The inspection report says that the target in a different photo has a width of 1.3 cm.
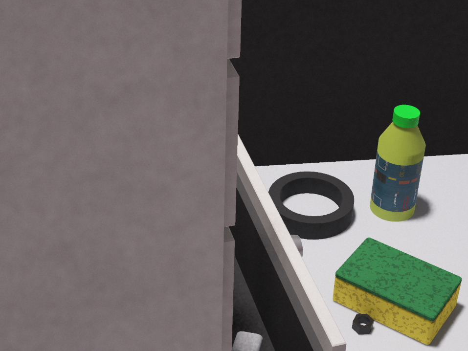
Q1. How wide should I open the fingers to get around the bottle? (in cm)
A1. 5.4

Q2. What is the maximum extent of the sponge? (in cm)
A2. 12

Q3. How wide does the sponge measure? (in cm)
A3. 8.1

